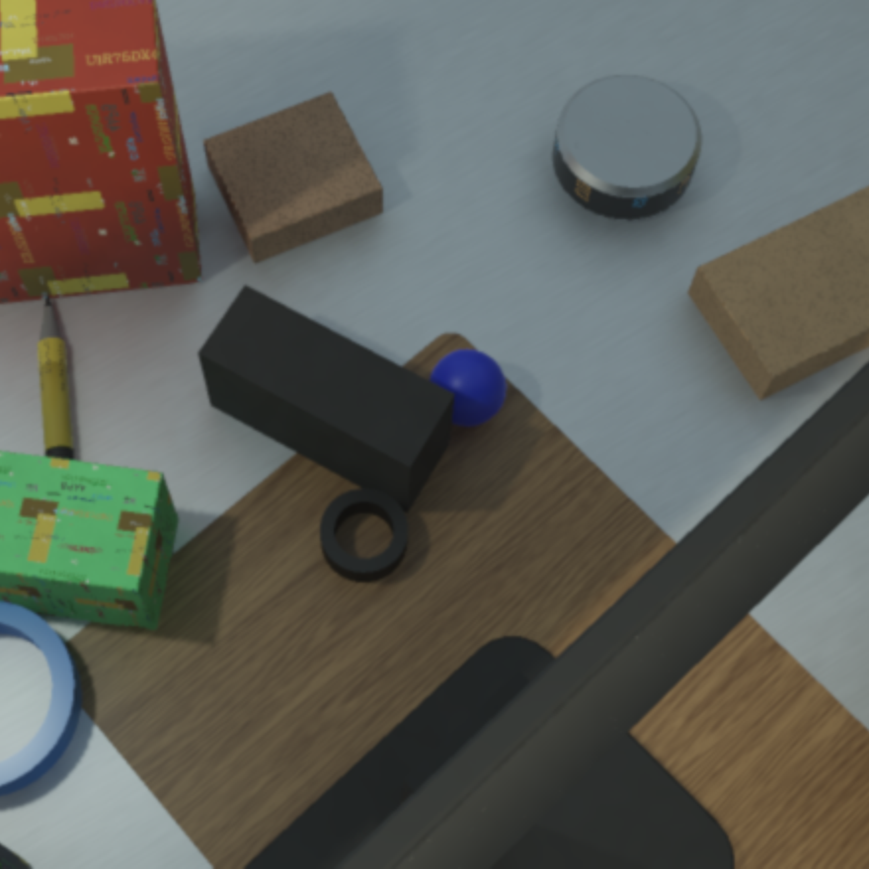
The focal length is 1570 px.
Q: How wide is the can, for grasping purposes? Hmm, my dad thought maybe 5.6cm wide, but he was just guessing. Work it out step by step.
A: Depth ≈ 92.0 cm
Endpoints: (553, 148), (700, 148)
Apparent span = 700 - 553 = 147 px
Real span = depth · apparent span / focal length = 92.0 · 147 / 1570 = 8.6 cm
